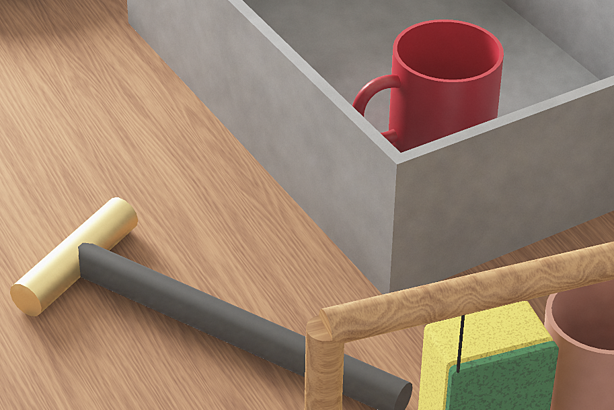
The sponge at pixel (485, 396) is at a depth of 88.7cm.
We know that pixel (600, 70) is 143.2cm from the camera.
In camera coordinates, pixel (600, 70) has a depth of 143.2cm.
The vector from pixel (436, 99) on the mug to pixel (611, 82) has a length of 13.1cm.
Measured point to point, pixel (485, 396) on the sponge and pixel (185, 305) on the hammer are 35.2cm apart.
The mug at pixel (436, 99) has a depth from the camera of 129cm.
